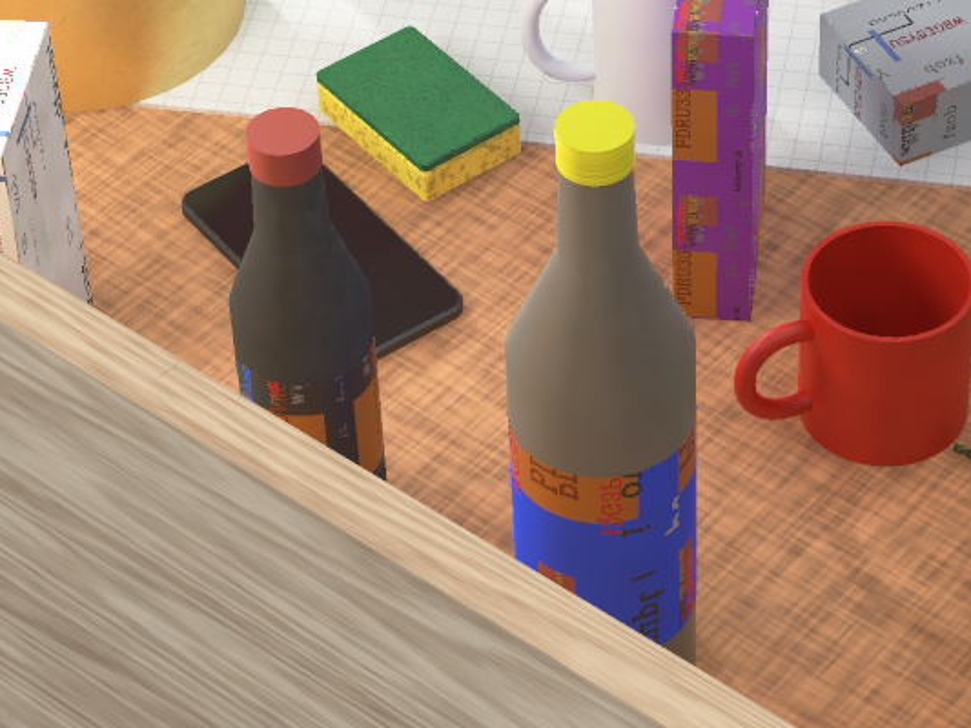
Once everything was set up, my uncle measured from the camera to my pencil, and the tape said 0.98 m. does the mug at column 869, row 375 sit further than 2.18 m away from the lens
no
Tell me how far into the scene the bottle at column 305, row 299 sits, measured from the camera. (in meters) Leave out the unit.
1.45
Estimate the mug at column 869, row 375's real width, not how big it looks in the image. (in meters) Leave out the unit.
0.09
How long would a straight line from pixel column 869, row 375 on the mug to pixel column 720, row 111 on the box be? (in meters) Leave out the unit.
0.14
